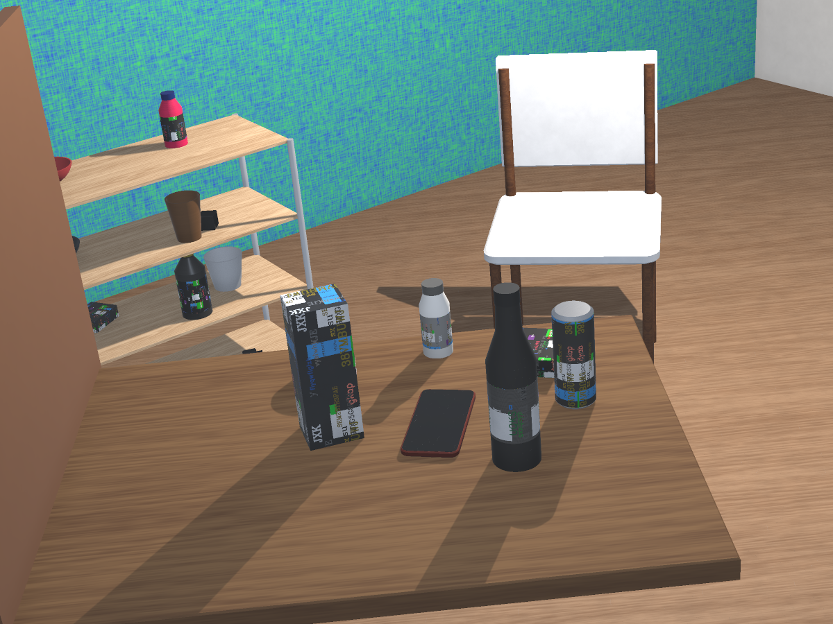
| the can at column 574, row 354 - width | 5 cm |
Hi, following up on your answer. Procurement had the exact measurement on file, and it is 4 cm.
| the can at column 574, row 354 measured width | 4 cm |
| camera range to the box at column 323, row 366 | 125 cm |
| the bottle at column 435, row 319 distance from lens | 141 cm |
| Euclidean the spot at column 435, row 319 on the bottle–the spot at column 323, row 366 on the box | 20 cm |
